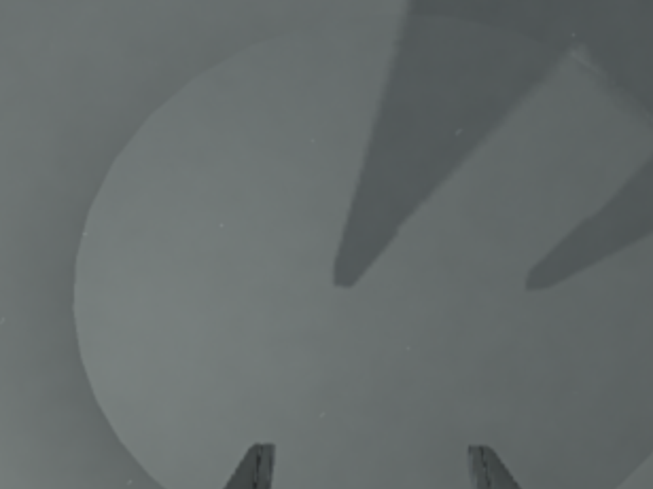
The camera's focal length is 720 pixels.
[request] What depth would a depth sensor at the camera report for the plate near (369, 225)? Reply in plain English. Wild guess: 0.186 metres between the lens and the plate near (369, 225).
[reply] 0.159 metres.
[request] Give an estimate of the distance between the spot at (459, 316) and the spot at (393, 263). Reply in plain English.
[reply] About 0.021 metres.
